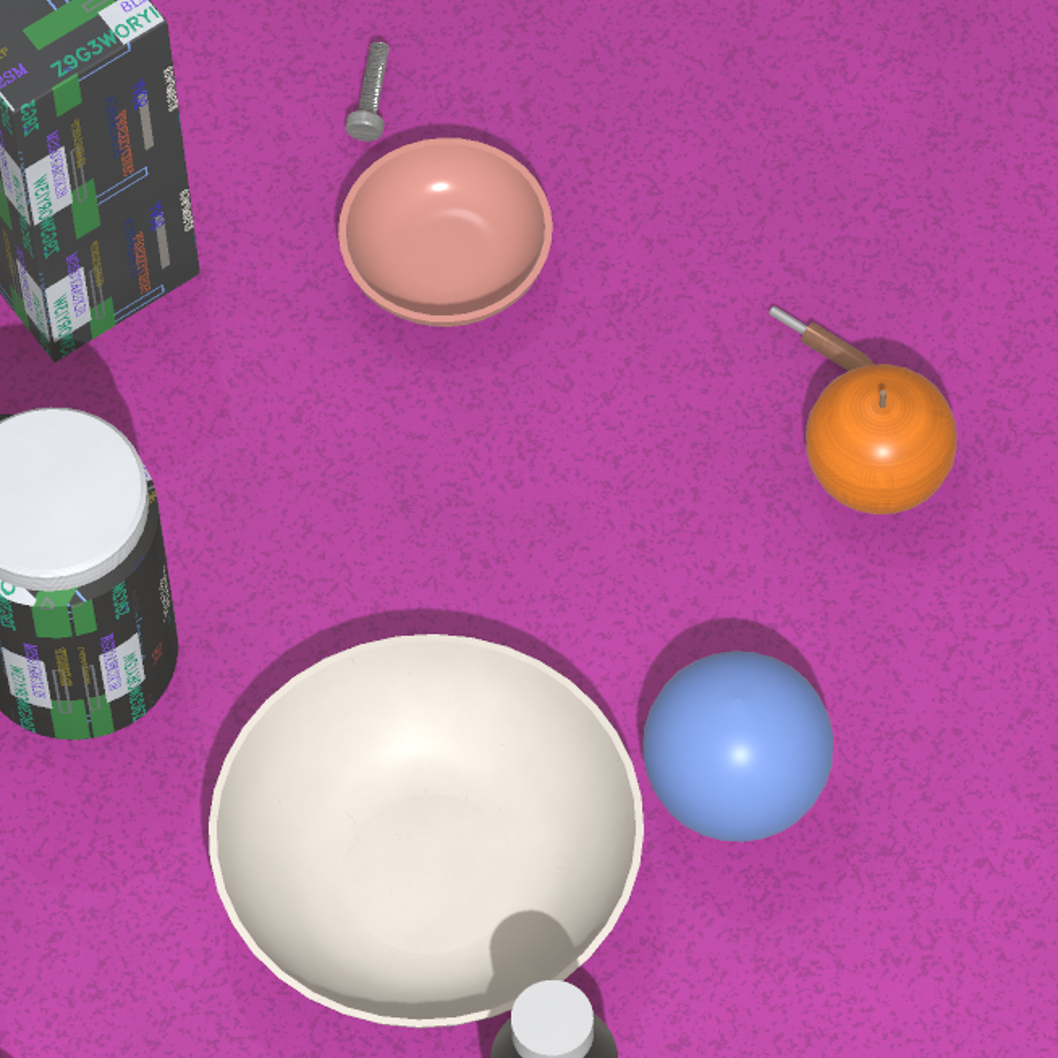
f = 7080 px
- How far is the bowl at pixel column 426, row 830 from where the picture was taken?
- Looks like 9 feet.
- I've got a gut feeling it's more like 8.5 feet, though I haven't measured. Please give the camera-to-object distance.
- 9 feet from the camera.
